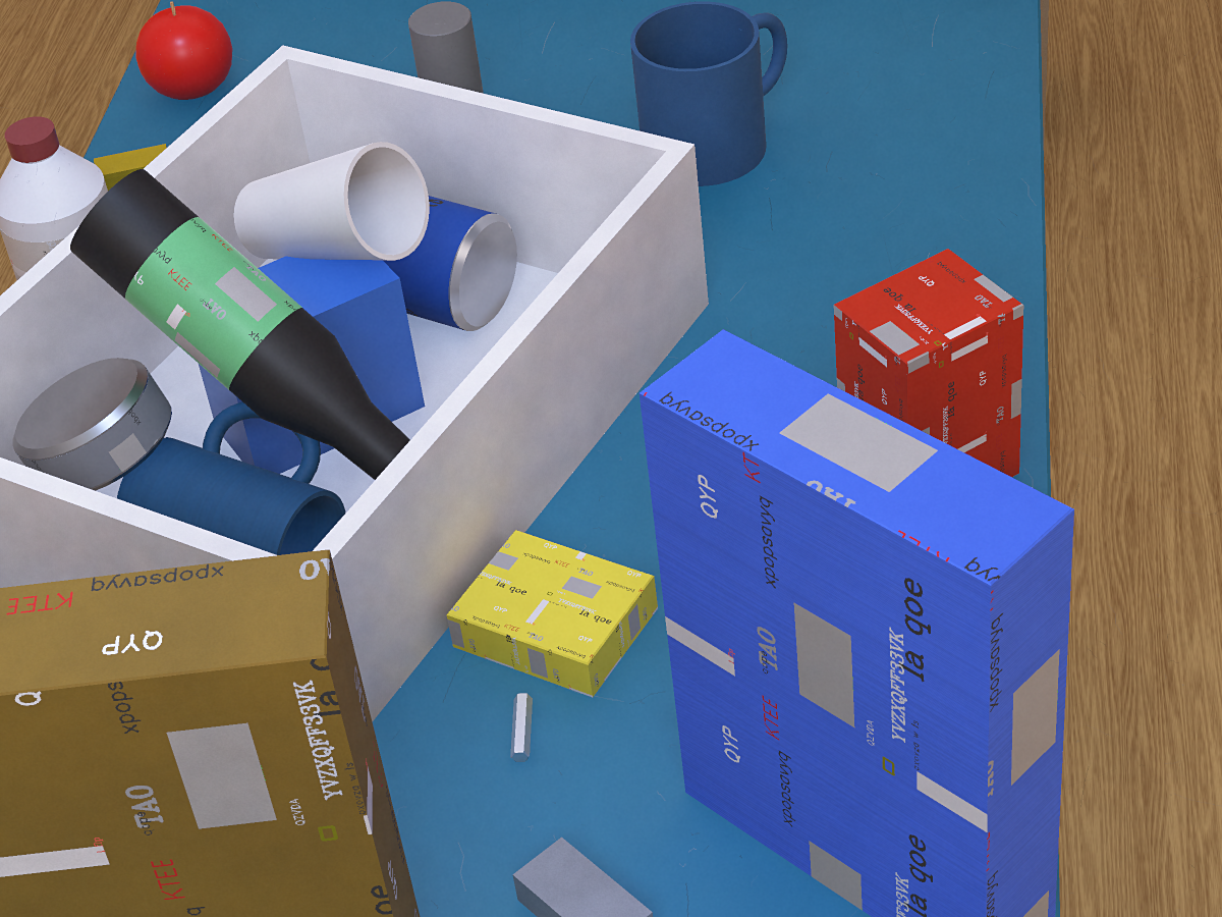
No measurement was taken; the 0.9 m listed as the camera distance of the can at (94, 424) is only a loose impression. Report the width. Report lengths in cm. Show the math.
Distance from the camera ≈ 129.8 cm
Opposite edges: (31, 468), (157, 384)
Apparent span = √((157 − 31)² + (468 − 384)²) = 151 px
Focal length ≈ 2360 px
True span = distance from the camera × apparent span / focal length = 129.8 × 151 / 2360 = 8.3 cm
